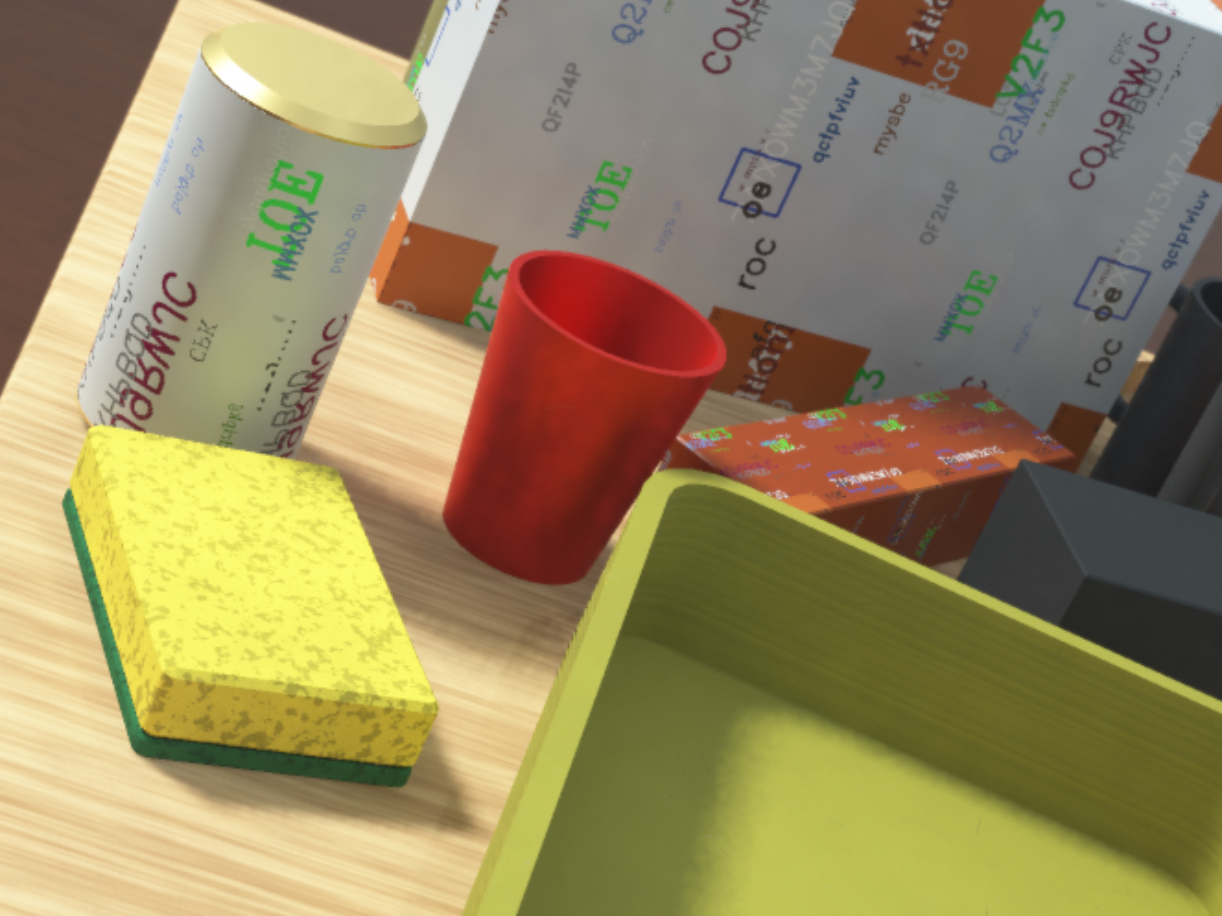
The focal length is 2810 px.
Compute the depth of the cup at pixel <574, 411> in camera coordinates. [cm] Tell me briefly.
Approximately 81cm.
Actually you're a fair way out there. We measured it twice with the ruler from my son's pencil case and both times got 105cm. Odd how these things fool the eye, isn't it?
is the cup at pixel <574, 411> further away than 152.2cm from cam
No
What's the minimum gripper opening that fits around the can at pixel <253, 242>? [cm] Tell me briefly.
8.3cm
